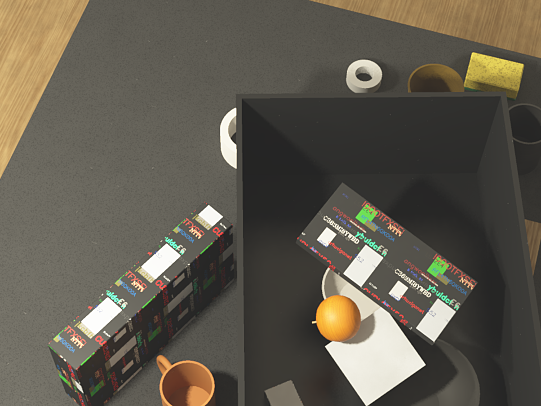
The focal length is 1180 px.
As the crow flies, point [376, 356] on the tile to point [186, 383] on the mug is 0.28 m.
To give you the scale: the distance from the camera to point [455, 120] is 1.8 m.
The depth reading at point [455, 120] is 1.8 m.
